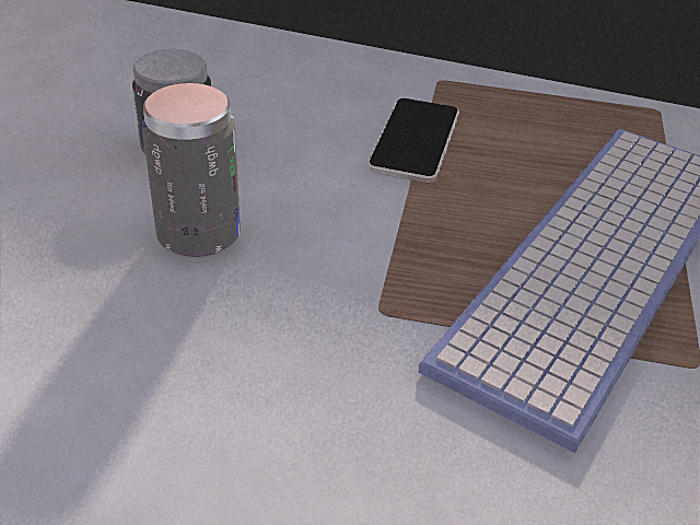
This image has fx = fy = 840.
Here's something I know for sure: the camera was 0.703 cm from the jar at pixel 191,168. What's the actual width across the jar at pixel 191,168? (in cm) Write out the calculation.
0.703 cm can't be right, so I'll go by the picture.
Distance from the camera ≈ 70.3 cm
Edges: (148, 173), (237, 167)
Size in the image = √((237 - 148)² + (173 - 167)²) = 89 px
True size = distance from the camera · size in the image / focal length = 70.3 · 89 / 840 = 7.4 cm
